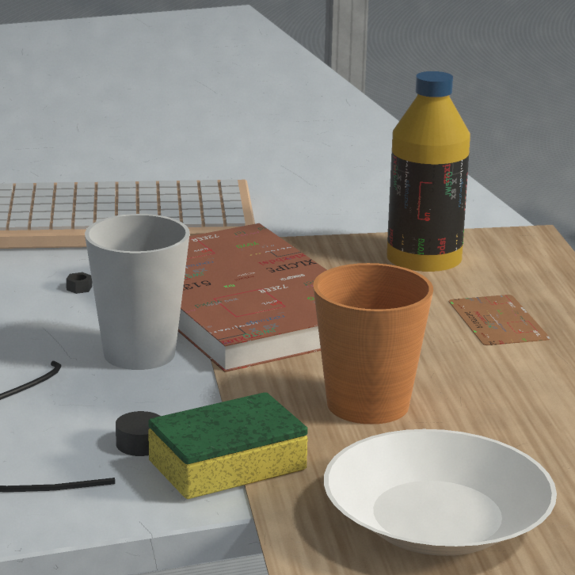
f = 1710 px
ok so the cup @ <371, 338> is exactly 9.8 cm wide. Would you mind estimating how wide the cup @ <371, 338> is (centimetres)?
9.8 cm

